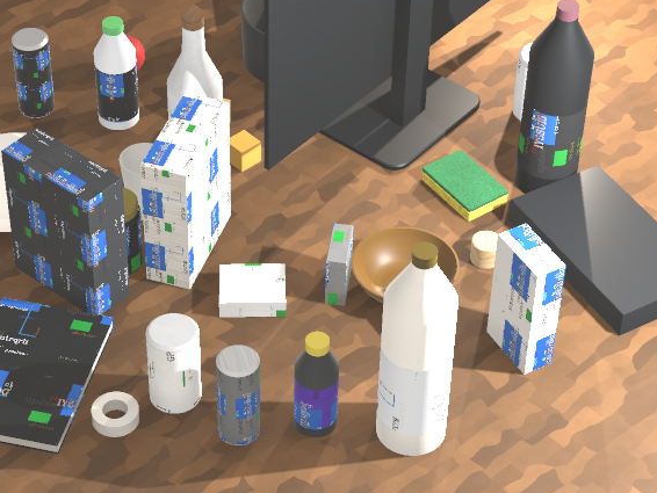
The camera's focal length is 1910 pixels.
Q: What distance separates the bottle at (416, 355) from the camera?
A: about 2.26 m
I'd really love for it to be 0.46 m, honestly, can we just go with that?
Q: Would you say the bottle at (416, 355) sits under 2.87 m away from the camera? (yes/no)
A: yes
